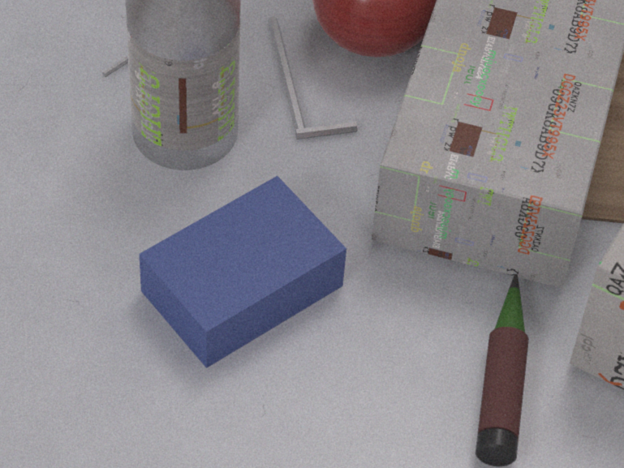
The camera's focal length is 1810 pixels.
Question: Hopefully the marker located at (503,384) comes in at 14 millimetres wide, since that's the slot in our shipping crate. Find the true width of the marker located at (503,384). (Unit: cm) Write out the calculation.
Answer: Depth: about 78.1 cm
Opposite edges: (485, 368), (525, 372)
Apparent size = sqrt((525 - 485)^2 + (372 - 368)^2) = 40 px
Actual size = depth * apparent size / focal length = 78.1 * 40 / 1810 = 1.7 cm
